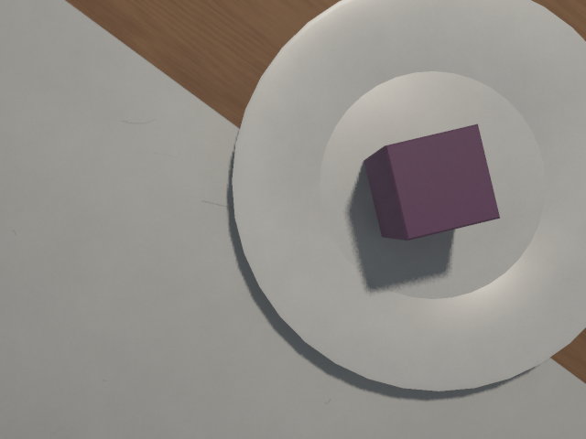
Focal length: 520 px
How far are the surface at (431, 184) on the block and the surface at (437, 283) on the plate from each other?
8.2 cm
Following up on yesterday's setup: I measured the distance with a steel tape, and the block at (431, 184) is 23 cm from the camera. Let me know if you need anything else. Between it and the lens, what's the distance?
23 cm
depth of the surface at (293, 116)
27.8 cm
